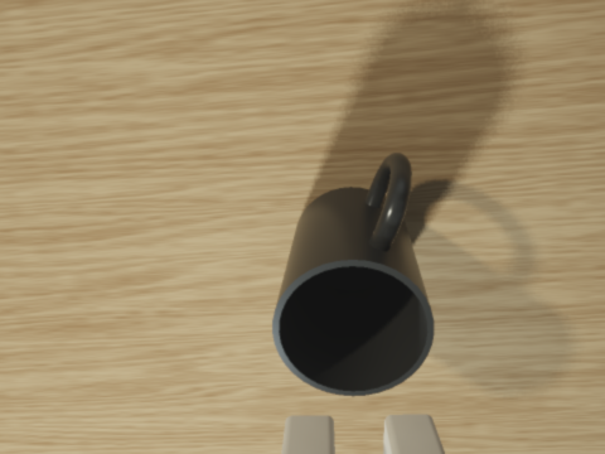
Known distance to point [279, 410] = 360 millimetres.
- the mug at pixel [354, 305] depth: 292 millimetres
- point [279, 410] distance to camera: 360 millimetres
